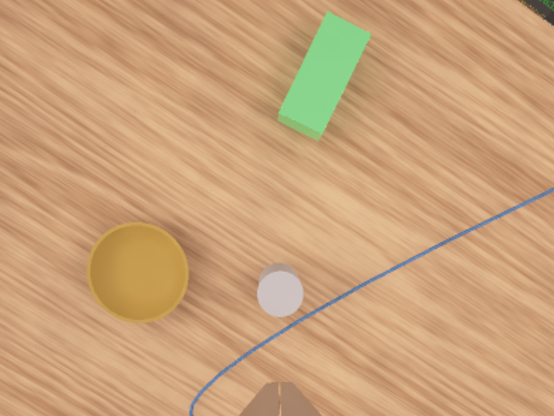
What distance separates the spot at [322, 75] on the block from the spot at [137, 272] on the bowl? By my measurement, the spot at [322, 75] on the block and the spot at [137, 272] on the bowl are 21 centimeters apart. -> 21 centimeters
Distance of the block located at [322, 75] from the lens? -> approximately 32.7 centimeters
